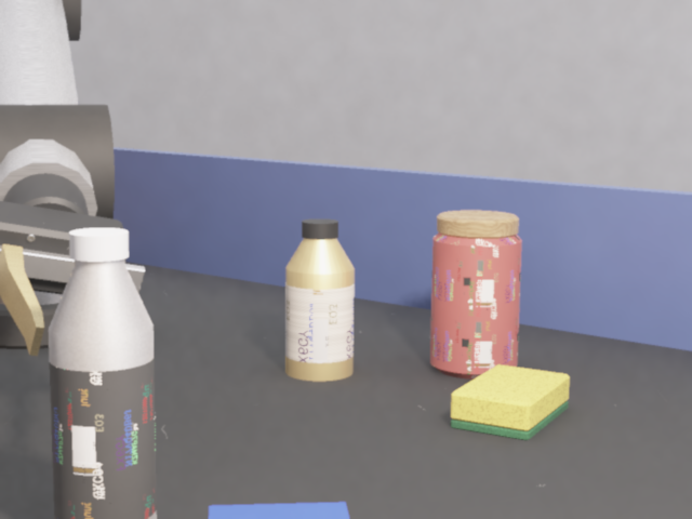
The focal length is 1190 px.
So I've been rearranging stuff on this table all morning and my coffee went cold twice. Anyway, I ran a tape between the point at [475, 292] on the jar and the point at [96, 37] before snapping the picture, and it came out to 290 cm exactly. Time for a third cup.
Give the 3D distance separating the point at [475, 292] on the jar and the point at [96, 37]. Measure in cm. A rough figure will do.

290 cm

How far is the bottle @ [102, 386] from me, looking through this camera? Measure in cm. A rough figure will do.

51 cm

